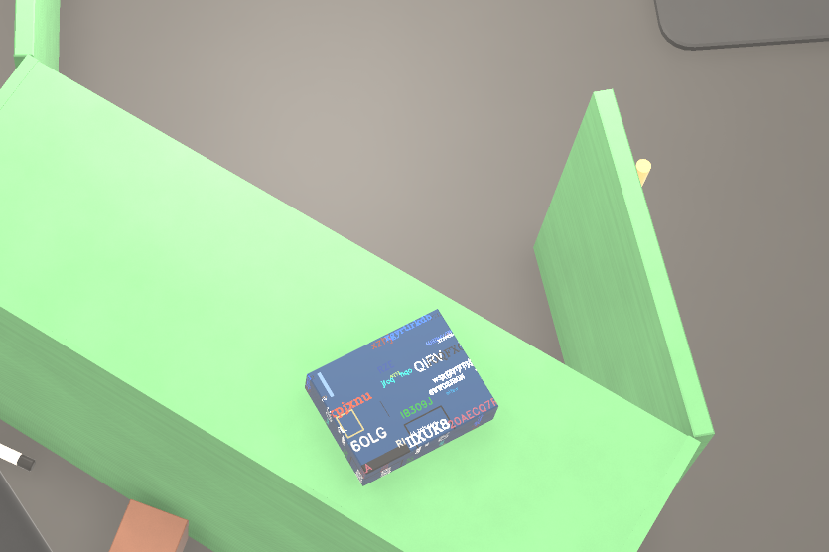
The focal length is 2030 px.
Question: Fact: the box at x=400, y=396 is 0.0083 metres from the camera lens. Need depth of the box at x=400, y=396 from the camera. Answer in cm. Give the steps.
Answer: 0.0083 metres can't be right, so I'll go by the picture.
Real size ≈ 10.2 cm
Opposite edges: (331, 432), (469, 360)
Apparent size = √((469 − 331)² + (432 − 360)²) = 156 px
Distance from the camera = focal length × real size / apparent size = 2030 × 10.2 / 156 = 132.7 cm
